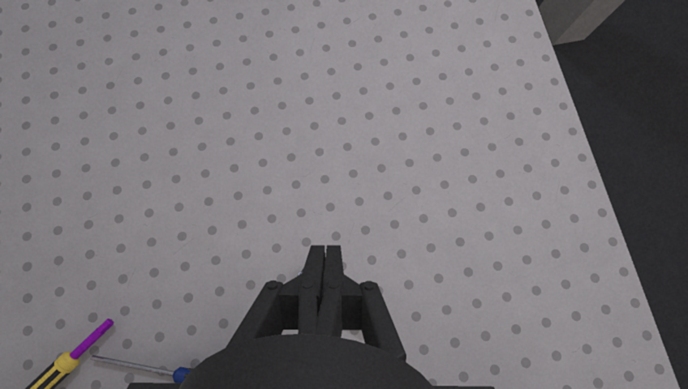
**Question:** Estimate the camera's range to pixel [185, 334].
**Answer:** Its depth is about 28.5 cm.

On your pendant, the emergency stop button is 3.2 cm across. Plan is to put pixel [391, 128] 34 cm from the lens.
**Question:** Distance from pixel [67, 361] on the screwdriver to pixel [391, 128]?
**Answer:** Straight line: 32 cm.

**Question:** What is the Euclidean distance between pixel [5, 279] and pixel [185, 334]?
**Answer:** They're about 15.9 cm apart.

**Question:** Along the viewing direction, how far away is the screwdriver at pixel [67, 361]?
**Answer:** 26.8 cm.

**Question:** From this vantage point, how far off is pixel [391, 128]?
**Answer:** Roughly 32.5 cm.

